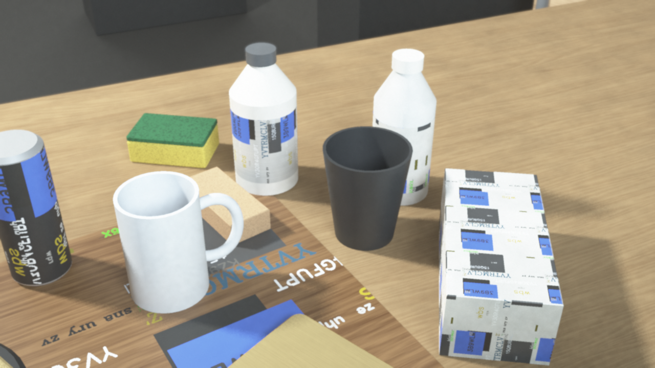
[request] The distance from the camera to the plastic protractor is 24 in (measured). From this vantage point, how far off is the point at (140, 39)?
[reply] 130.3 in
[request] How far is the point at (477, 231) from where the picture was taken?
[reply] 24.5 in
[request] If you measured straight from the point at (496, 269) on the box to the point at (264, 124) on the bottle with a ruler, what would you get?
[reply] 10.9 in
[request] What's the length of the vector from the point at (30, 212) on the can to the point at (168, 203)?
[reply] 4.4 in
